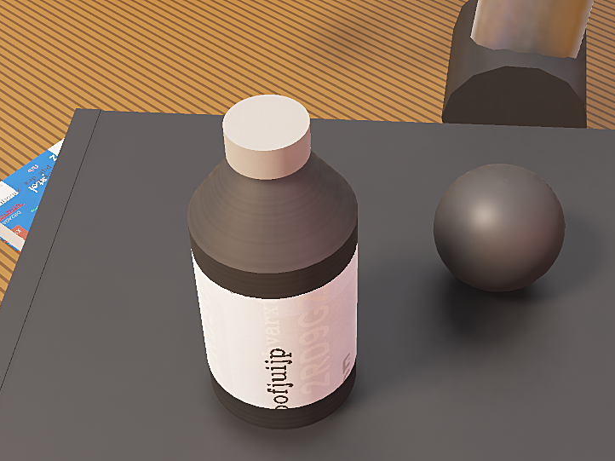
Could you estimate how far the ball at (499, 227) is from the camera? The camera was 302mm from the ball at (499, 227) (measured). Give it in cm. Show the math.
Distance = 30.2 cm (as stated)
So the depth is 30.2 cm.
